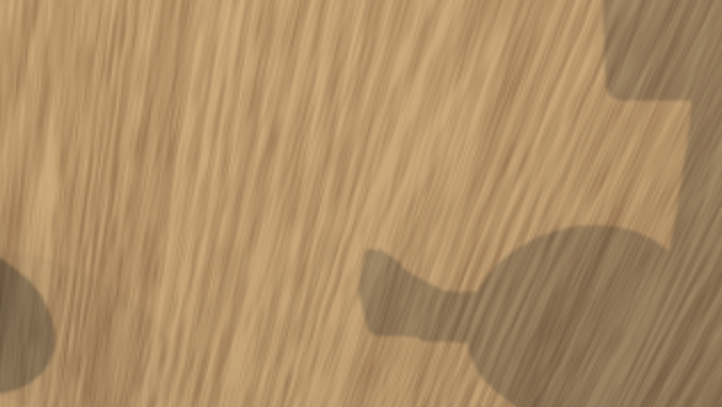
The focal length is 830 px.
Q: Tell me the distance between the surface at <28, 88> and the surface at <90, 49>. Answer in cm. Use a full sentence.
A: Measured point to point, the surface at <28, 88> and the surface at <90, 49> are 2.8 centimetres apart.
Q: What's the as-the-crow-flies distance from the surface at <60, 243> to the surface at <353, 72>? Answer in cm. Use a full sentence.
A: Measured in 3D, the distance from the surface at <60, 243> to the surface at <353, 72> is 13.2 centimetres.
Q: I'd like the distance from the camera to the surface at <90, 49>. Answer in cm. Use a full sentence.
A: In camera coordinates, the surface at <90, 49> has a depth of 28.8 centimetres.
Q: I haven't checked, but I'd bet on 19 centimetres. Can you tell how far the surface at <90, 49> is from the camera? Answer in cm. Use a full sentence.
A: The camera depth at the surface at <90, 49> is 28.8 centimetres.
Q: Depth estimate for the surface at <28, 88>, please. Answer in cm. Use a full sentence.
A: Seen from the camera, the surface at <28, 88> lies at a depth of 29.3 centimetres.
